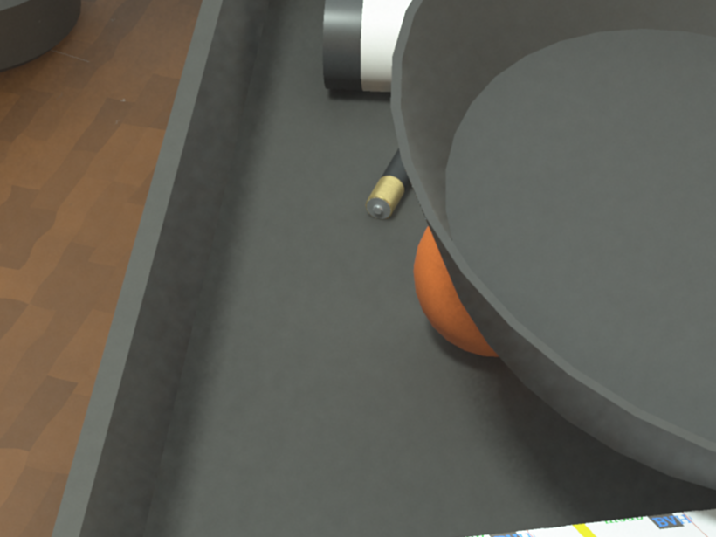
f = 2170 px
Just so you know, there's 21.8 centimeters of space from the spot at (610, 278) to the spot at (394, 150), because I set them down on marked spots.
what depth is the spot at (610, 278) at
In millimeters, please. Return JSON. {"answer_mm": 723}
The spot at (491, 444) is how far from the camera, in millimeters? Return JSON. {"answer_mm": 777}
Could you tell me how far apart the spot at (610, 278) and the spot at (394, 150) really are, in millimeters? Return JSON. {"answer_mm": 218}
